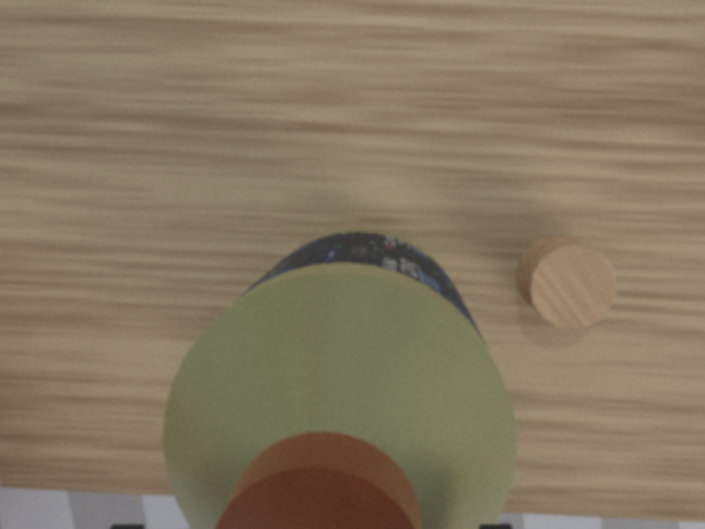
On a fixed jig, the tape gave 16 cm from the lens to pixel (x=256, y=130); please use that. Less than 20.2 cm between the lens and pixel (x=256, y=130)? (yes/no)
Yes.
